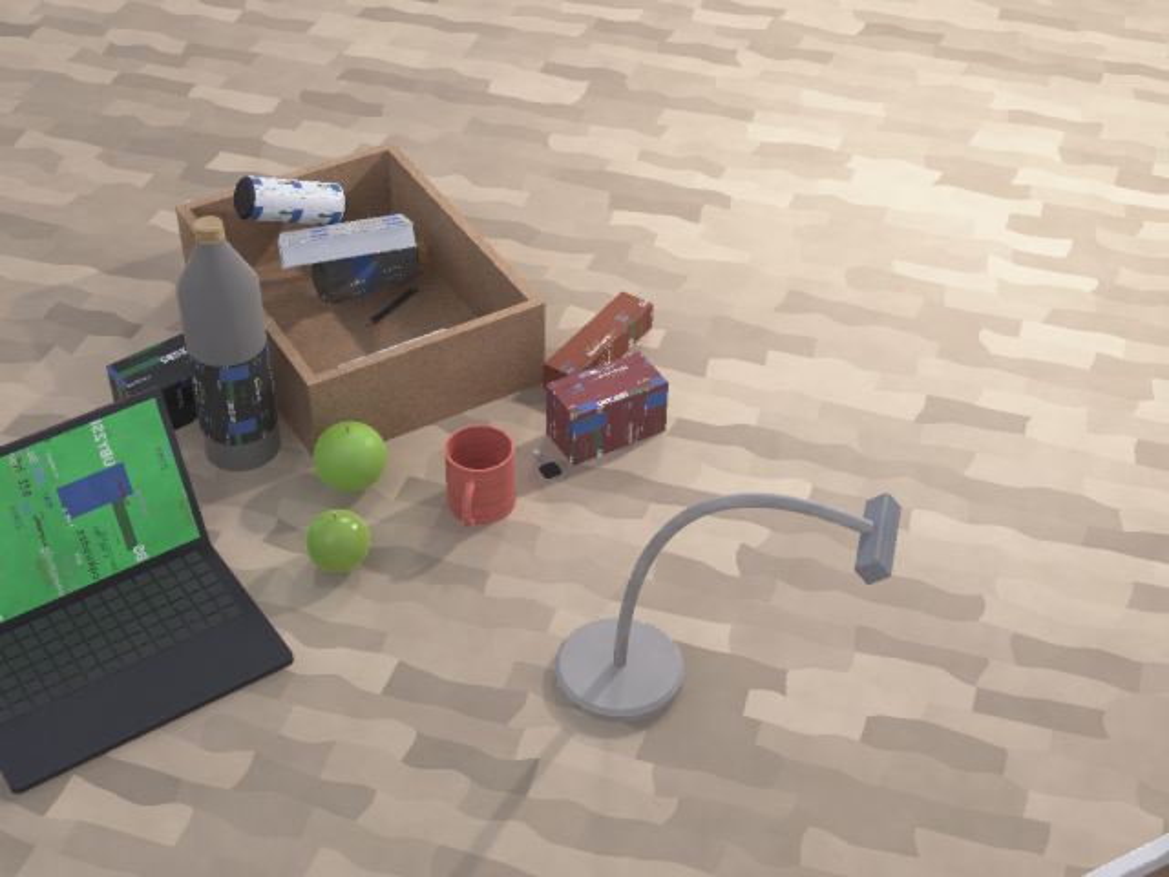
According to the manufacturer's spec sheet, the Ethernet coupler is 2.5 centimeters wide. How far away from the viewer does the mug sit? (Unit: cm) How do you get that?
Physical size ≈ 7.4 cm
Edges: (446, 475), (514, 475)
Apparent size = 514 - 446 = 68 px
Focal length ≈ 1780 px
Distance = focal length × physical size / apparent size = 1780 × 7.4 / 68 = 193.7 cm
